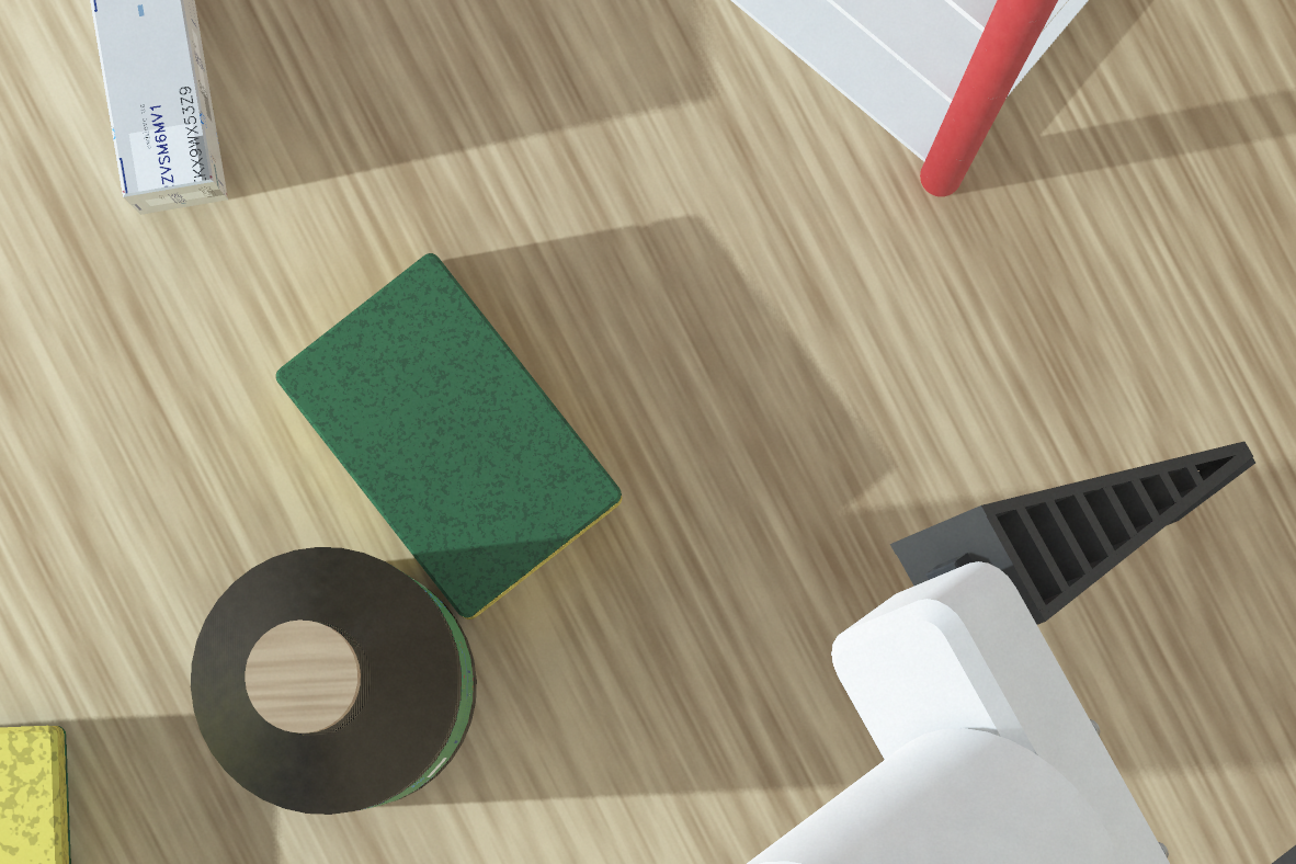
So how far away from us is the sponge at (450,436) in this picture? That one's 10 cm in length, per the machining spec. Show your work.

Real span ≈ 10.0 cm (your figure)
Edges: (352, 312), (547, 561)
Apparent span = √((547 − 352)² + (561 − 312)²) = 316 px
Focal length ≈ 6430 px
Distance = focal length × real span ÷ apparent span = 6430 × 10.0 ÷ 316 = 203.5 cm
